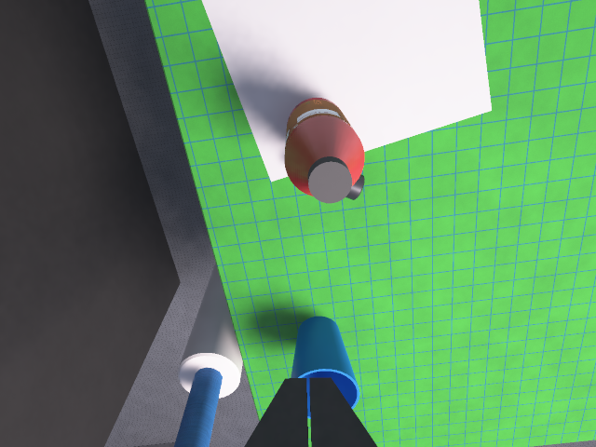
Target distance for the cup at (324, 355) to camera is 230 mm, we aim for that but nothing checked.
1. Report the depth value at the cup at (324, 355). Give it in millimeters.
462
